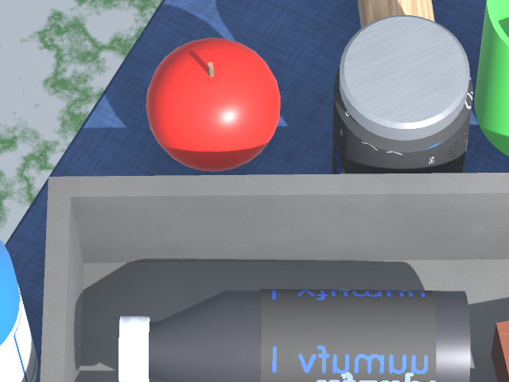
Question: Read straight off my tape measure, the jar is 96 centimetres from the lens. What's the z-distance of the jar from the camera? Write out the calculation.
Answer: Depth = 96.0 cm (from the question)
There's nothing to calculate: the depth is 96.0 cm.
